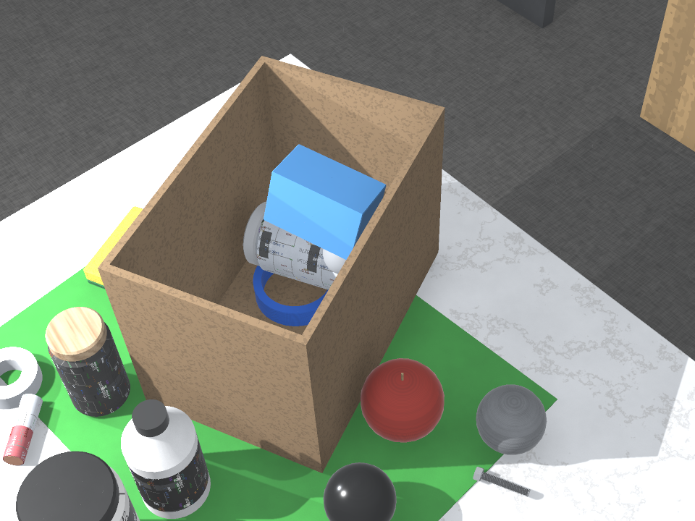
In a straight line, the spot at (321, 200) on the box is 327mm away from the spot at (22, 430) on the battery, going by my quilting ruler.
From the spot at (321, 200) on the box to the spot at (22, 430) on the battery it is 327mm.
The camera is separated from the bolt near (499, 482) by 845mm.
